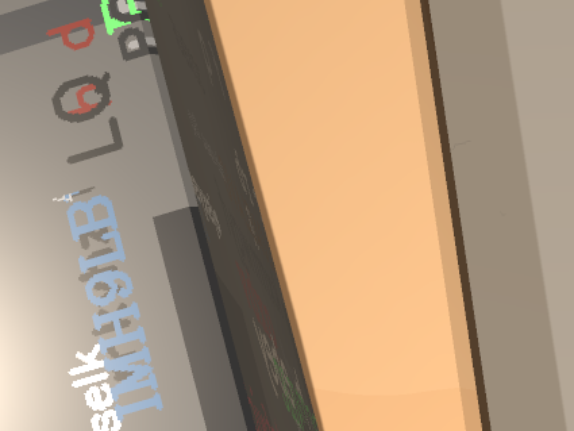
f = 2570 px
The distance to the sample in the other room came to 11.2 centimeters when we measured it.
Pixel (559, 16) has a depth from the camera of 132.6 centimeters.
